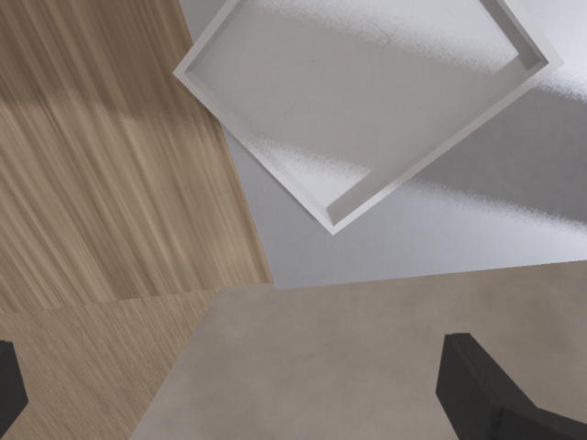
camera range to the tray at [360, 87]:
19.8 cm
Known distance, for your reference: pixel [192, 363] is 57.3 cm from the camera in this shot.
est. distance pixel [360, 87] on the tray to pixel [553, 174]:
10.9 cm
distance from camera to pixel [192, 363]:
57.3 cm
